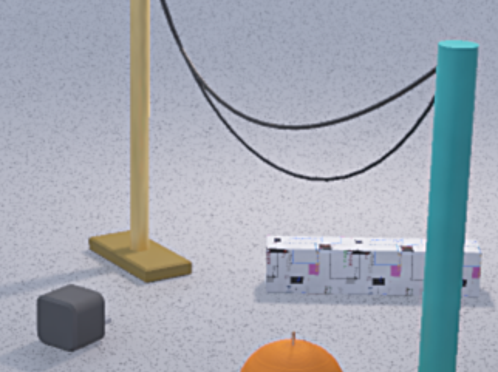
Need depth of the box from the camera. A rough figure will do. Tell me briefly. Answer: Roughly 1.4 meters.
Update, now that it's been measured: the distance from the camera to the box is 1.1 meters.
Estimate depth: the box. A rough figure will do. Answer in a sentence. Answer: No need to estimate: it's 1.1 meters.
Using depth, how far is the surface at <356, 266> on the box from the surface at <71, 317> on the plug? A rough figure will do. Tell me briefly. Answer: 0.2 meters
